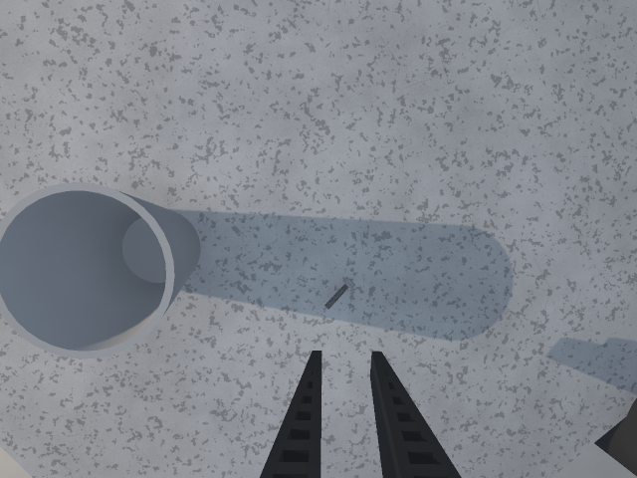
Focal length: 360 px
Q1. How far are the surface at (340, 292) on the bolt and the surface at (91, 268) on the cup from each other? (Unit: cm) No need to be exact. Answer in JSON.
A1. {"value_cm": 13}

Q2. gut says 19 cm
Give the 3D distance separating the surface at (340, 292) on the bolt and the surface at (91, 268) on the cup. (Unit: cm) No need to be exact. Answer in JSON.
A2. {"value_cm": 13}

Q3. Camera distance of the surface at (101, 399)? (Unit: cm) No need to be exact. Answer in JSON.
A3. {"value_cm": 22}

